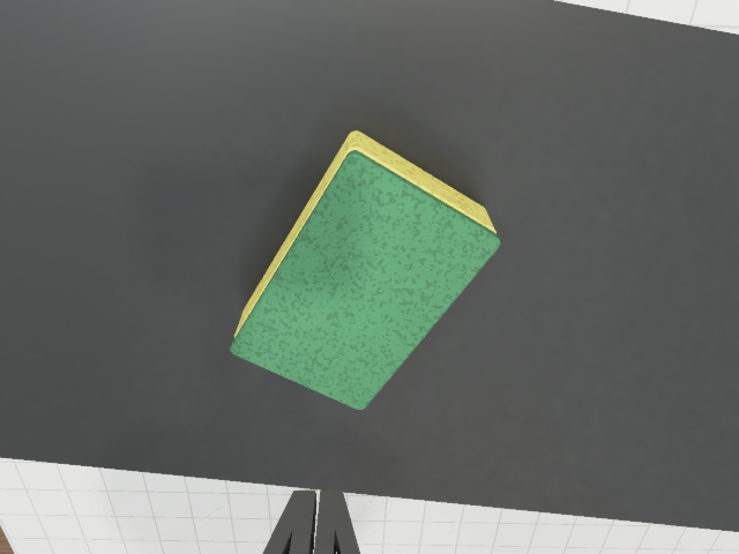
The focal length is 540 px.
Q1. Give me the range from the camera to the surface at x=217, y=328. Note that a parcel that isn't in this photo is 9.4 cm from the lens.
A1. 23.9 cm

